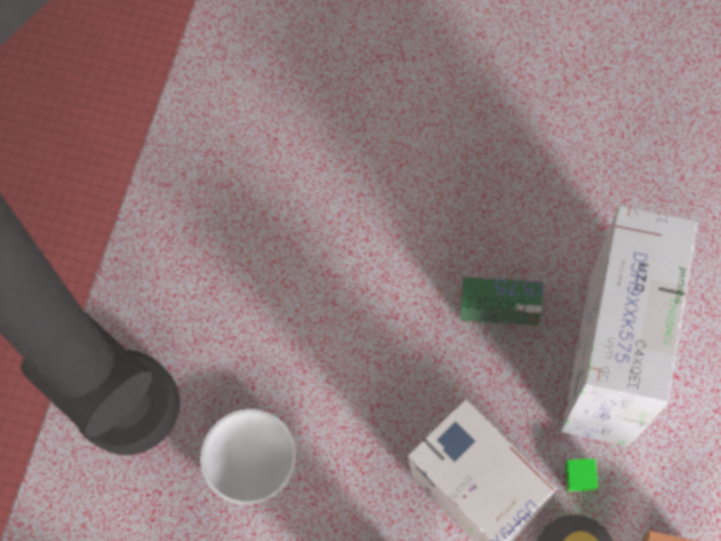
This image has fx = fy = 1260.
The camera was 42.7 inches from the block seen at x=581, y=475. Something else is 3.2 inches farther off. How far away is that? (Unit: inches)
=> 45.9 inches.
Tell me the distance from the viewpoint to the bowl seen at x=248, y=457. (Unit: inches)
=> Approx. 44.5 inches.
